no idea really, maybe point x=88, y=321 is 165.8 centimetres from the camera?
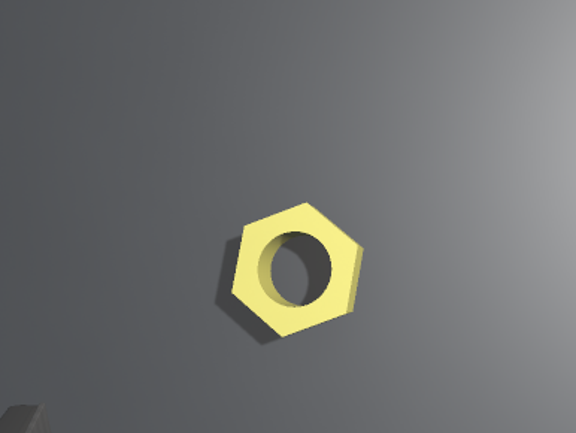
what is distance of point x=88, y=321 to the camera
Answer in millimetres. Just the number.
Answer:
292
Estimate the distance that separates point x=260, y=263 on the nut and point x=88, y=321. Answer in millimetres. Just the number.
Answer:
72
